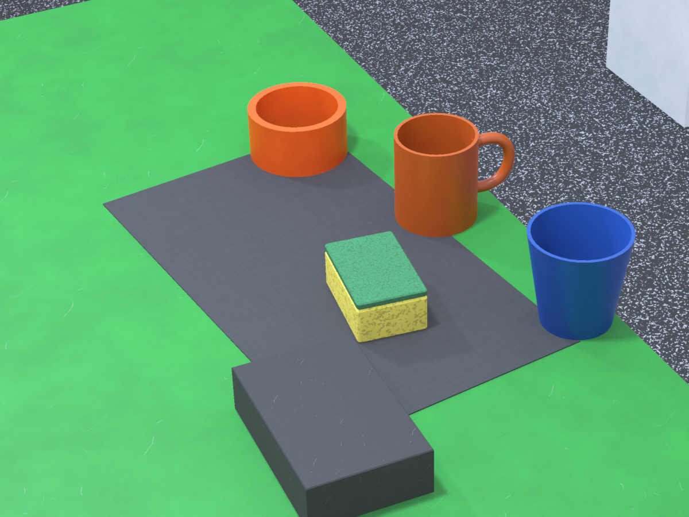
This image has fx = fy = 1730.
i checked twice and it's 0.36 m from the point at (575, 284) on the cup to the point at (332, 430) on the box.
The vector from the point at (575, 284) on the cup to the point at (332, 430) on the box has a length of 0.36 m.
